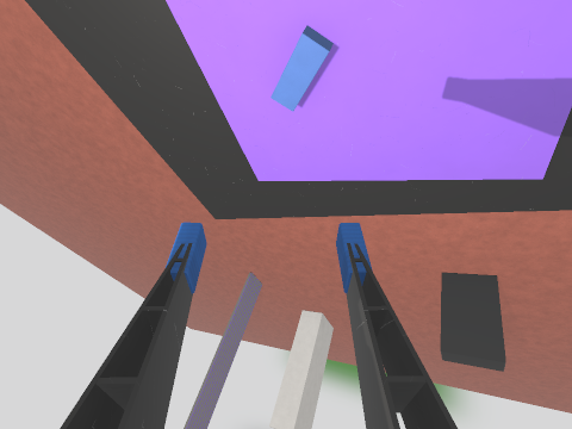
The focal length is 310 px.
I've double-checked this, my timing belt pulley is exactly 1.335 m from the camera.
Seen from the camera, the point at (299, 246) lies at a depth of 2.228 m.
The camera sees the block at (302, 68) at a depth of 0.349 m.
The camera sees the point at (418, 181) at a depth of 0.455 m.
